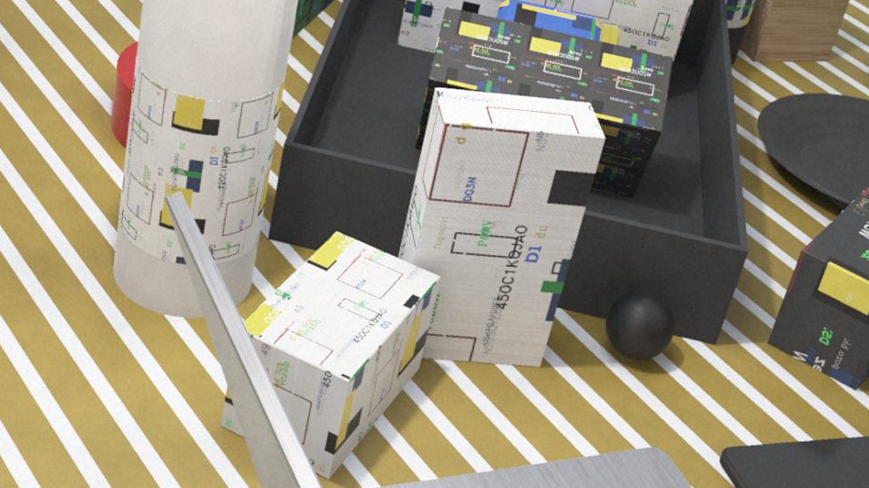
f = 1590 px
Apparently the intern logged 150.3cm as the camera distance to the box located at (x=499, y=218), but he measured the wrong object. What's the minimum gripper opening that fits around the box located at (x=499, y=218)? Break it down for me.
Distance from the camera ≈ 93.9 cm
Endpoints: (409, 209), (573, 245)
Apparent span = √((573 − 409)² + (245 − 209)²) = 168 px
Actual span = distance from the camera × apparent span ÷ focal length = 93.9 × 168 ÷ 1590 = 9.9 cm
